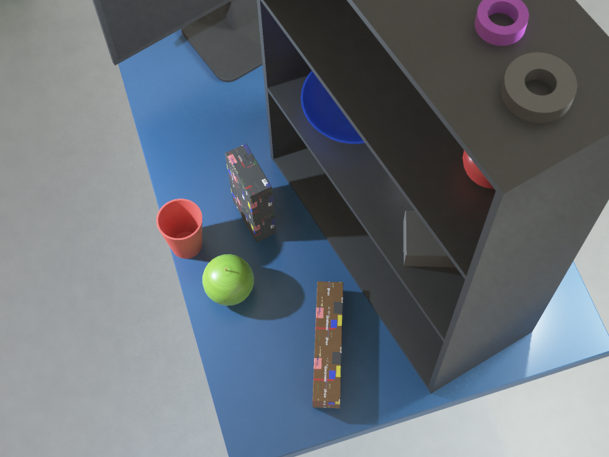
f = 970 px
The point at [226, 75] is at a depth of 180.3 cm.
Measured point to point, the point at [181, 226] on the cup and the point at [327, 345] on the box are 33 cm apart.
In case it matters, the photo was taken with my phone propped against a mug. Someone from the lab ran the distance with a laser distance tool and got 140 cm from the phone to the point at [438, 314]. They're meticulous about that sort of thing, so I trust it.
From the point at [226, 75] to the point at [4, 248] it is 120.4 cm.
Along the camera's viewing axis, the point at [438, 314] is 140 cm out.
